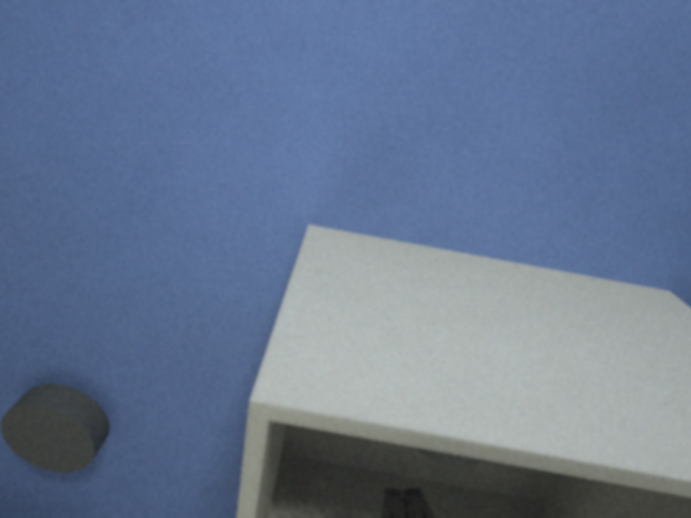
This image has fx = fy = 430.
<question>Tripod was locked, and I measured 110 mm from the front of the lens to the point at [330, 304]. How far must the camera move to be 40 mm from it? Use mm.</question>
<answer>70 mm</answer>
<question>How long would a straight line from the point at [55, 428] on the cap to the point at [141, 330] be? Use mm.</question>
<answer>64 mm</answer>
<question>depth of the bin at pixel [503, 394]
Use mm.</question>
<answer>91 mm</answer>
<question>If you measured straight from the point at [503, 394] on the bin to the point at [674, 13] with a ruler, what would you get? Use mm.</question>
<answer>118 mm</answer>
